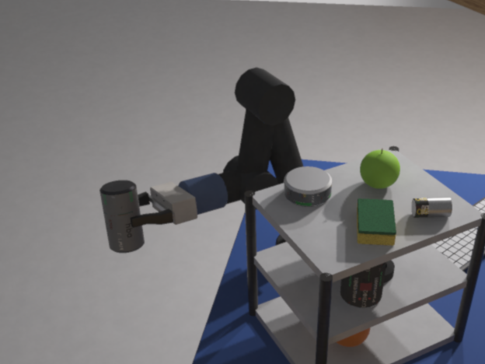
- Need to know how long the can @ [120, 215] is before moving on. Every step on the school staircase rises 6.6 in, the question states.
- 5.2 in
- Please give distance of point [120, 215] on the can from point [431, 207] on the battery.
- 21.3 in
